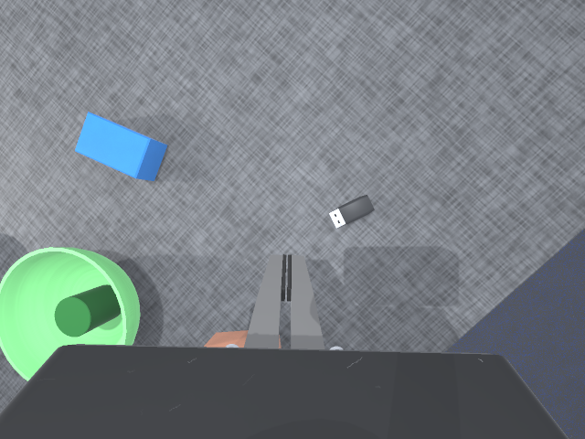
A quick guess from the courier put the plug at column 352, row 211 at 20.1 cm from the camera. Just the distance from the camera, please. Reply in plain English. Along the camera's viewing axis, the plug at column 352, row 211 is 23.5 cm out.
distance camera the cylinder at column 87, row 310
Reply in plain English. Relative to the camera, the cylinder at column 87, row 310 sits at a depth of 23.2 cm.
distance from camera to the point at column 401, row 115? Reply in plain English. The range from the camera to the point at column 401, row 115 is 23.5 cm.
